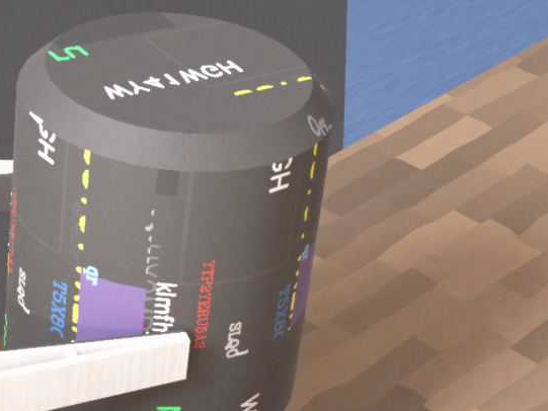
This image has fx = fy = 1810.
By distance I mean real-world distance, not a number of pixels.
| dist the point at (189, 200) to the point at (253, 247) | 2.1 cm |
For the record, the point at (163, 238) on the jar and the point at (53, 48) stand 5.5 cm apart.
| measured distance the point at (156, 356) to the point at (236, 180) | 4.4 cm |
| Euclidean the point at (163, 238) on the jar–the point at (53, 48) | 5.5 cm |
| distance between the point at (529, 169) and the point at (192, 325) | 24.1 cm |
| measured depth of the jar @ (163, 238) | 39.2 cm |
